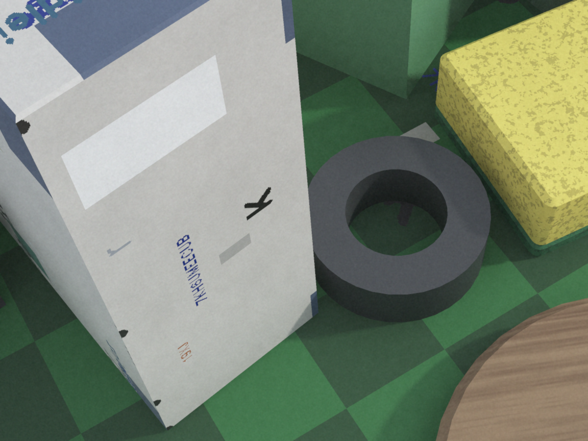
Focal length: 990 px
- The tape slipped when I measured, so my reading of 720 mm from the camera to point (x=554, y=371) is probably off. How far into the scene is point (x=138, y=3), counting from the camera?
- approx. 177 mm
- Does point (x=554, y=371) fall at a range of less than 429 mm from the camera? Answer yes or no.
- yes
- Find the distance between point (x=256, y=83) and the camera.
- approx. 205 mm
